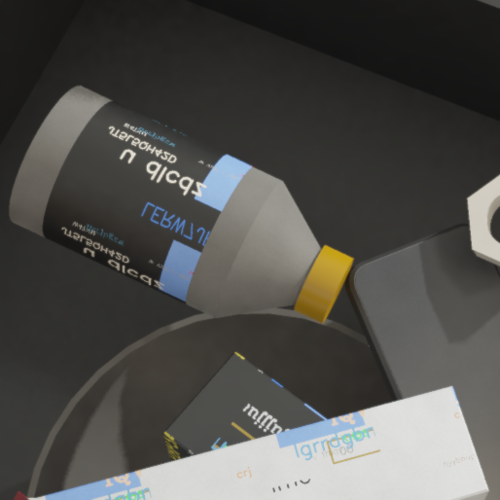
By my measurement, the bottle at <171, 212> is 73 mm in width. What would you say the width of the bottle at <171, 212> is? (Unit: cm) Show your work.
Actual size ≈ 7.3 cm (from the question)
No estimate is needed, so the answer is 7.3 cm.
